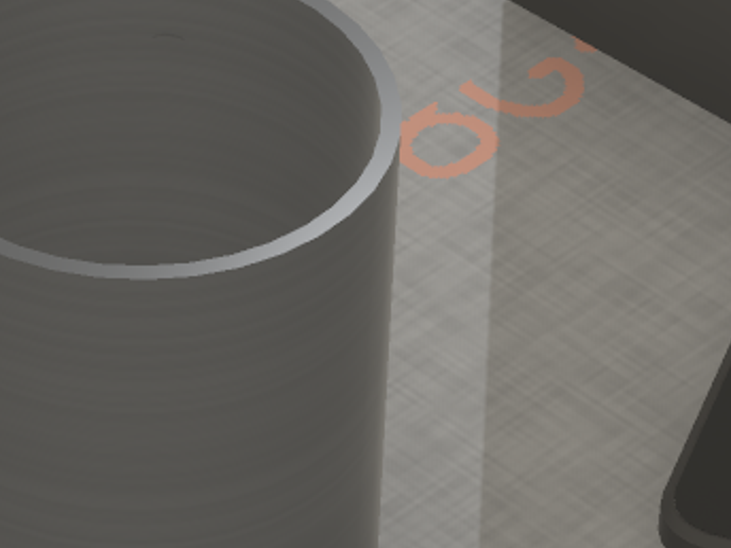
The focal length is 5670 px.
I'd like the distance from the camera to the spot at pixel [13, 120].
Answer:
87.3 centimetres
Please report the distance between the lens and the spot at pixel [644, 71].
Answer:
99.2 centimetres
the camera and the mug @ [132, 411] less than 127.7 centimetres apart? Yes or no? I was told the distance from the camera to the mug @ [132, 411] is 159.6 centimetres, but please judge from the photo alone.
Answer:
Yes
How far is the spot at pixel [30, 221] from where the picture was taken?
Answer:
88.8 centimetres
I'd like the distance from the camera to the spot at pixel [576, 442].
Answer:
92 centimetres
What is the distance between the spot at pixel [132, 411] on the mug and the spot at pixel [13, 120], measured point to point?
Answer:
7.2 centimetres
